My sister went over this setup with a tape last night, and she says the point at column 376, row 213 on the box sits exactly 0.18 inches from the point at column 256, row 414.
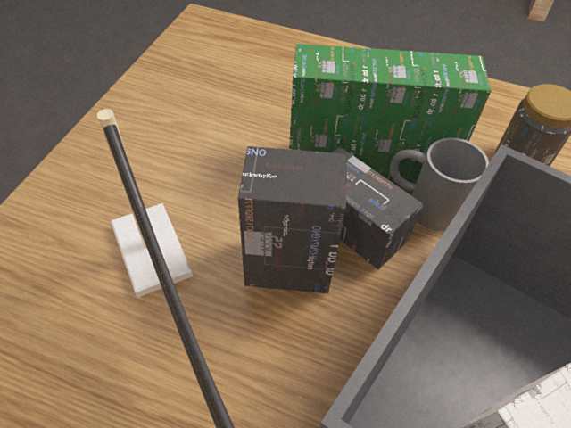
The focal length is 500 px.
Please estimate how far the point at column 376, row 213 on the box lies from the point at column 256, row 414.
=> That 0.18 inches doesn't fit this picture. I'd estimate 9.2 inches.
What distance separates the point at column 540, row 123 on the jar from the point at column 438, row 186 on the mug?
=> 6.2 inches
